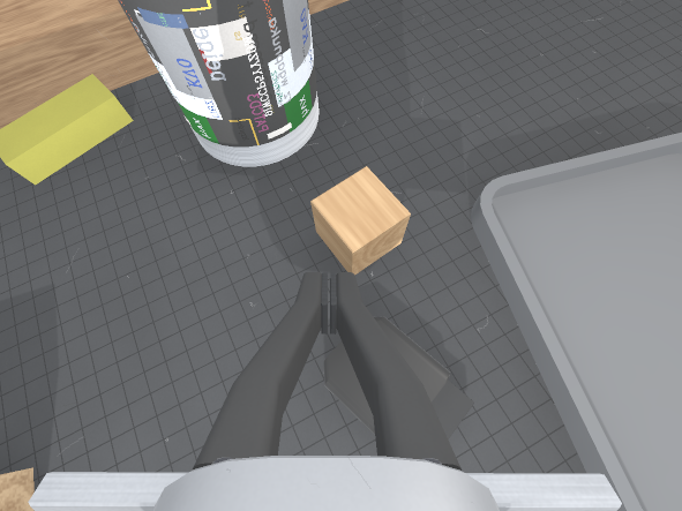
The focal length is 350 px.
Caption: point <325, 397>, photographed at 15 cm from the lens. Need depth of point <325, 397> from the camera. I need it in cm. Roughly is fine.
15 cm
